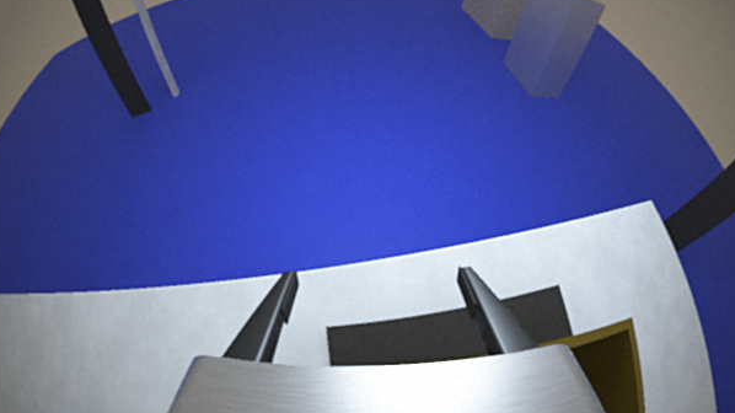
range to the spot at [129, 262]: 106.4 cm
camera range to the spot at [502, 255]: 26.7 cm
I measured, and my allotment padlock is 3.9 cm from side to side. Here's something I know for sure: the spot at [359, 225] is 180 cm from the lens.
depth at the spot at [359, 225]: 180 cm
